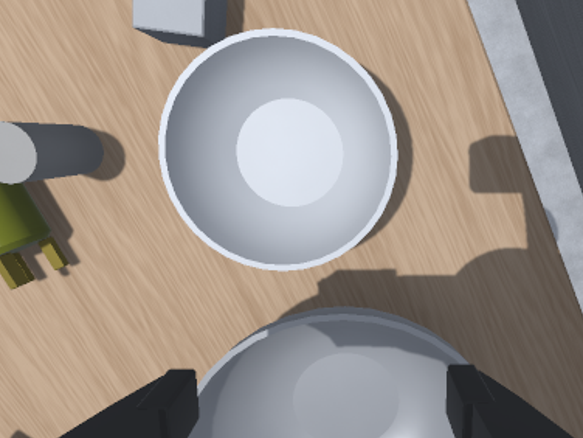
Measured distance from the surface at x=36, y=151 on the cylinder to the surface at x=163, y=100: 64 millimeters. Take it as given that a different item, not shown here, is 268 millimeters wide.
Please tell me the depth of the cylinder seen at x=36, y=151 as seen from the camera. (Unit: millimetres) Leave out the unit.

197

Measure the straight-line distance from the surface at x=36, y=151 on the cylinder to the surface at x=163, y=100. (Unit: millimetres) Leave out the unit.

64

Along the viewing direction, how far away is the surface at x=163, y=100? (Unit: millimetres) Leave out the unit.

232

